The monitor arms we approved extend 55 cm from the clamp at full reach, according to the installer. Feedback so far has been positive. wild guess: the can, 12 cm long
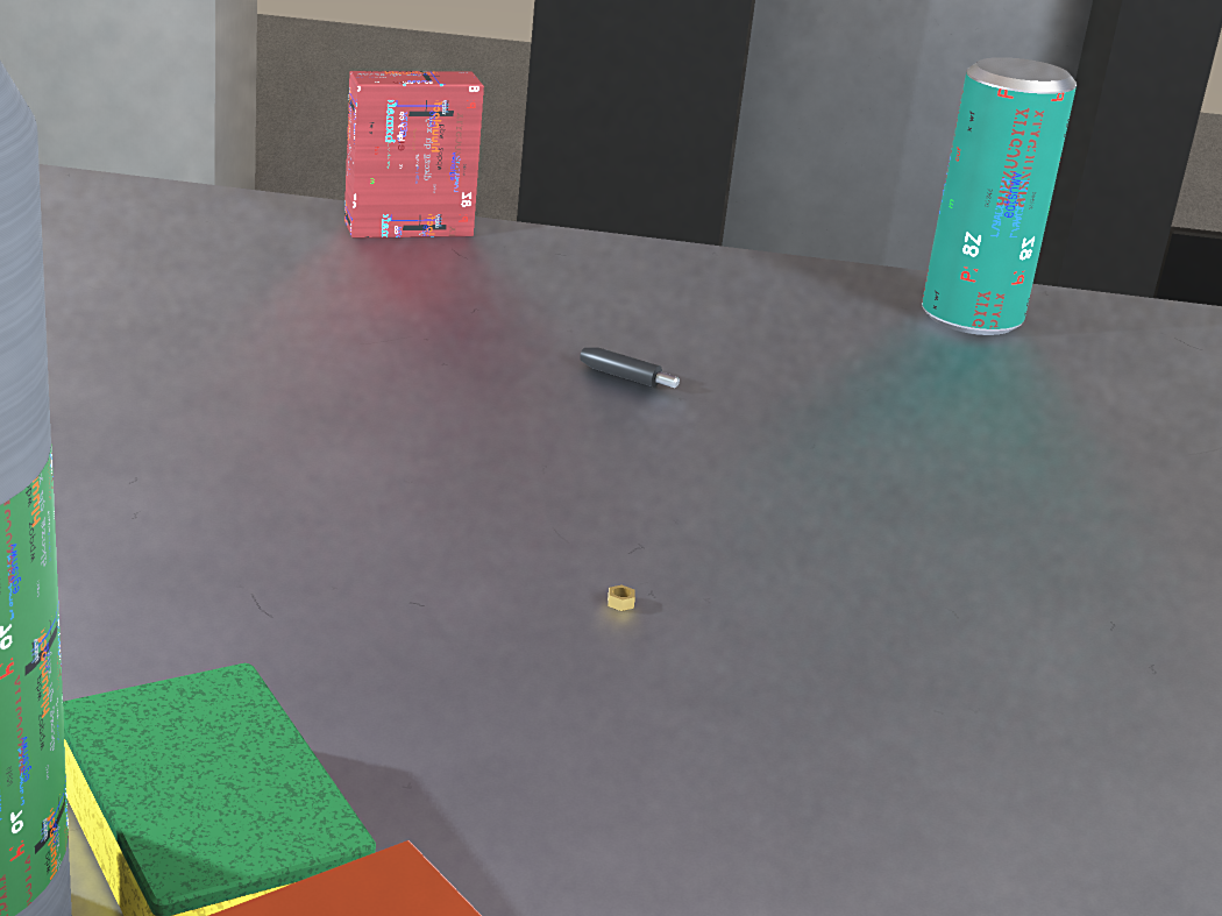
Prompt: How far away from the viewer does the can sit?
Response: 90 cm

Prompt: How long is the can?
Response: 14 cm

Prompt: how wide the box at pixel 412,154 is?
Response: 7 cm

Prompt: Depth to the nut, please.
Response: 67 cm

